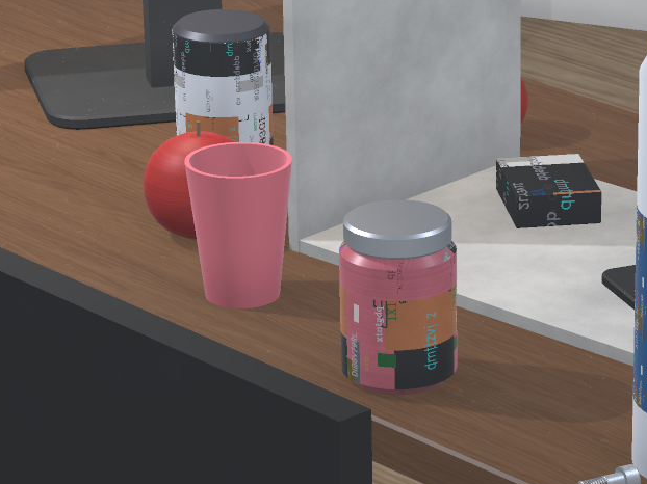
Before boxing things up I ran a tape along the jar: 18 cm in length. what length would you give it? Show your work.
Actual span = 18.0 cm (given)
There's nothing to calculate: the length is 18.0 cm.
